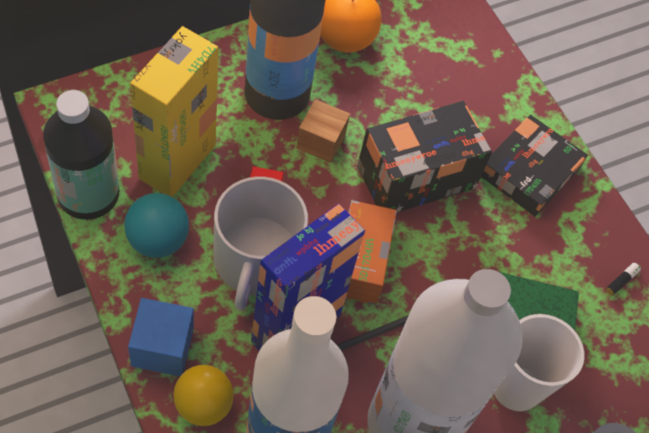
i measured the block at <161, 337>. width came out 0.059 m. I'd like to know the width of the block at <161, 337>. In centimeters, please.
It's 5.9 centimetres, as stated.
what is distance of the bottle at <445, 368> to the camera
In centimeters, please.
That's 84.5 centimetres.
